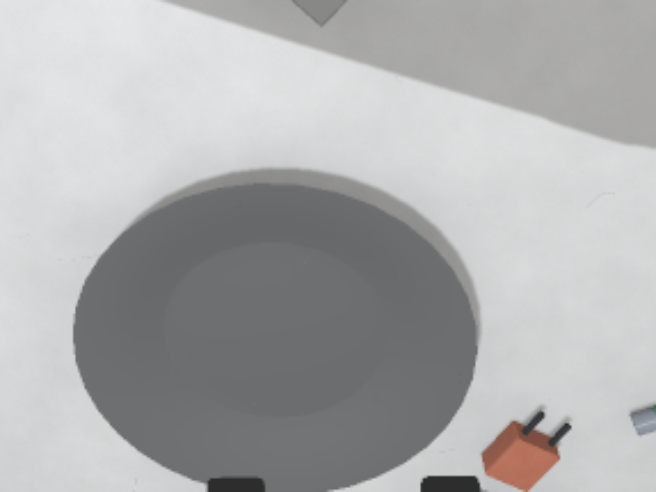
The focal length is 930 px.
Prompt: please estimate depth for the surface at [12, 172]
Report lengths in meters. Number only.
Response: 0.476

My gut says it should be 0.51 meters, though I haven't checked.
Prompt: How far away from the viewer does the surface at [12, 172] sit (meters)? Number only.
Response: 0.476

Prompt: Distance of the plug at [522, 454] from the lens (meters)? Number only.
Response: 0.567

